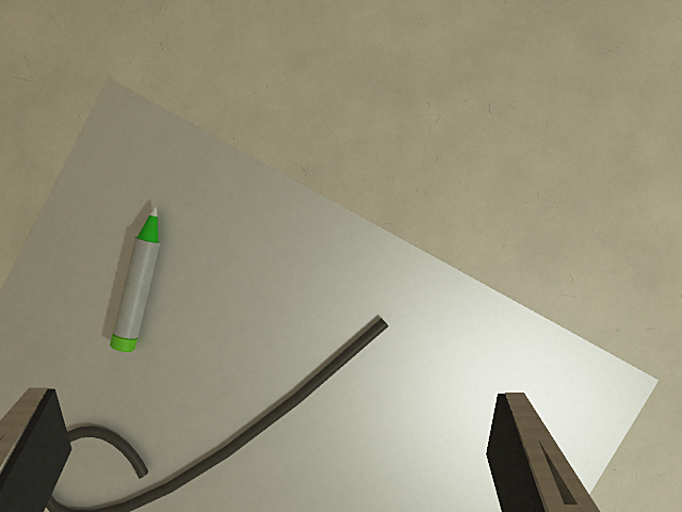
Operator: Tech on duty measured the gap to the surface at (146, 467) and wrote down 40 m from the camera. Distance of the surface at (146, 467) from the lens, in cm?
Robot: 40 m can't be right. It looks like about 40 cm.
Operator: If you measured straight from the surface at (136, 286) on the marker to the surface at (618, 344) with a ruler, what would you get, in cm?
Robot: Roughly 30.2 cm.
